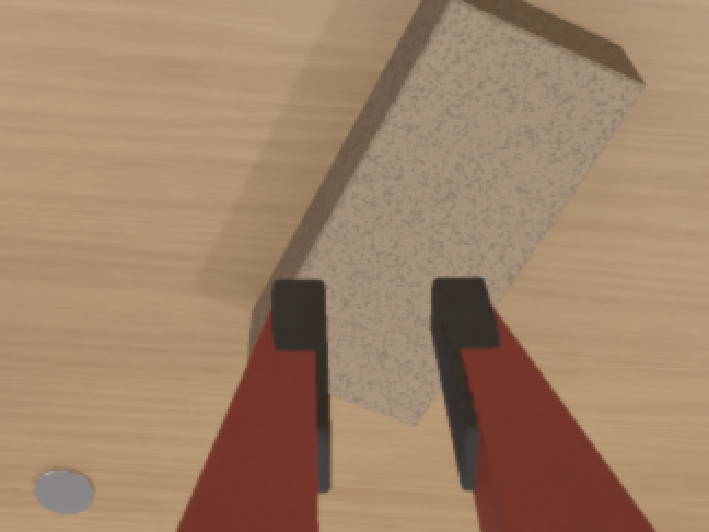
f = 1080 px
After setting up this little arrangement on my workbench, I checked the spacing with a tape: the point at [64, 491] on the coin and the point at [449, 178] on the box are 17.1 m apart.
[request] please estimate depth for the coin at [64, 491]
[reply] ~34.9 centimeters
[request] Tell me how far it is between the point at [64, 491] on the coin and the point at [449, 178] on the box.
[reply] Roughly 17.1 centimeters. The 17.1 m figure must have the wrong number or unit.
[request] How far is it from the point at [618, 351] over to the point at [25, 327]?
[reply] ~17.3 centimeters
